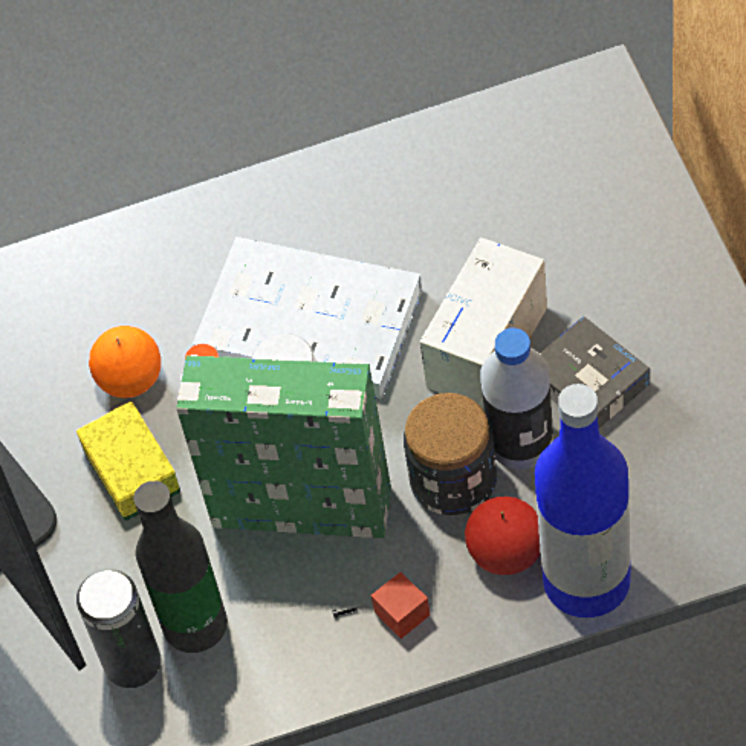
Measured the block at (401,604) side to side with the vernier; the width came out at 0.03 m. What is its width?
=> 0.03 m
